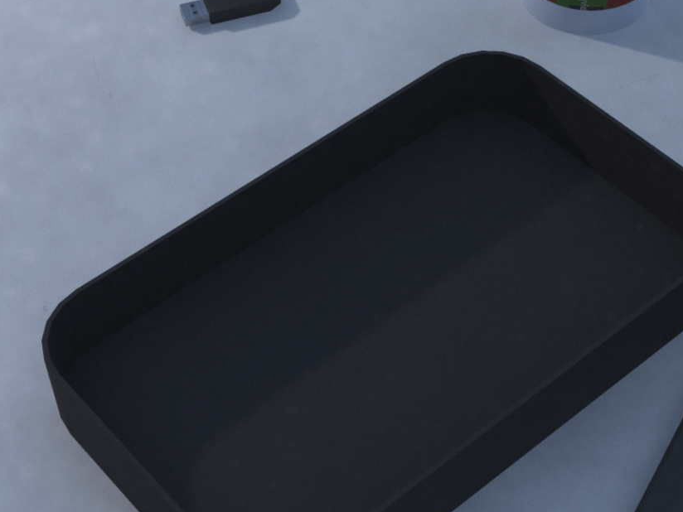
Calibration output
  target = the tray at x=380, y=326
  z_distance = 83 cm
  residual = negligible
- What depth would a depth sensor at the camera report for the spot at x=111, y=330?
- 82.9 cm.
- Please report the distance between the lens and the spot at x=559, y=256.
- Depth: 85.9 cm.
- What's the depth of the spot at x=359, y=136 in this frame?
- It's 87.8 cm away.
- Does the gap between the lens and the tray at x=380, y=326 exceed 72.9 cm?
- yep
